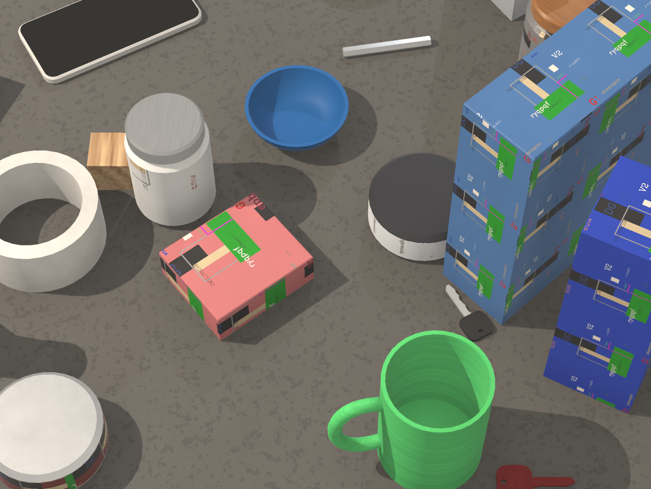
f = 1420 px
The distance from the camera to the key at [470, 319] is 107.2 centimetres.
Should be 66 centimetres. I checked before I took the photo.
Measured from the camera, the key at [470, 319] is 66 centimetres away.
